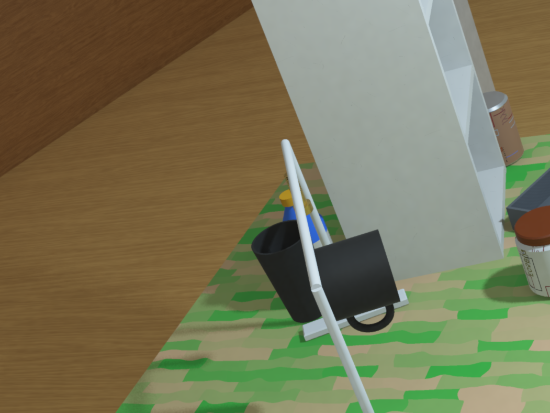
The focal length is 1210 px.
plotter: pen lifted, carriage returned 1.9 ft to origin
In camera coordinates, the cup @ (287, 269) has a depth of 4.9 ft.
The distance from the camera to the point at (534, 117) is 11.4 ft.
